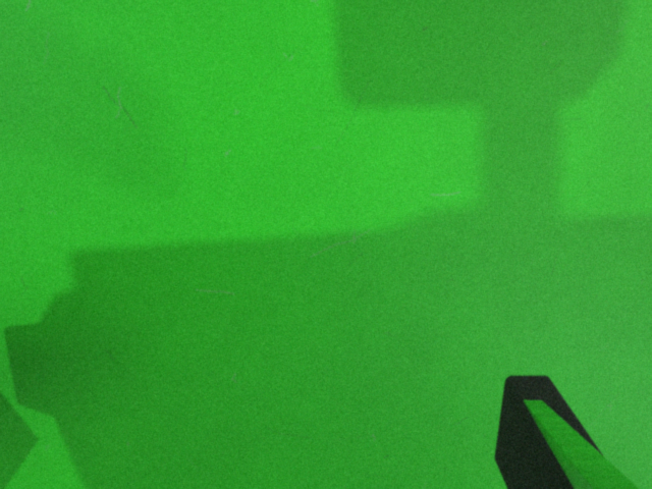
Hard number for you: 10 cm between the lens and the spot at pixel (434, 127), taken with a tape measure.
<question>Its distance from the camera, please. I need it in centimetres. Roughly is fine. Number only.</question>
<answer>10</answer>
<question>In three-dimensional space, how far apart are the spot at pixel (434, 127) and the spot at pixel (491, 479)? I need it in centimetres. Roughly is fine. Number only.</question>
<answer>8</answer>
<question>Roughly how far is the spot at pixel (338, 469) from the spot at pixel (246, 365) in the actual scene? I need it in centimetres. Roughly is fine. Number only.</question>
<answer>3</answer>
